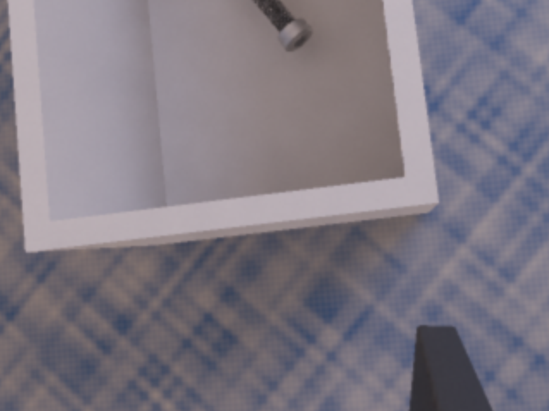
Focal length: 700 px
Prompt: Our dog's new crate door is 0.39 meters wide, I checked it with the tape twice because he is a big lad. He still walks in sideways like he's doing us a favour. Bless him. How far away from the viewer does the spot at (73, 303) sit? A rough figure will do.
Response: around 0.21 meters

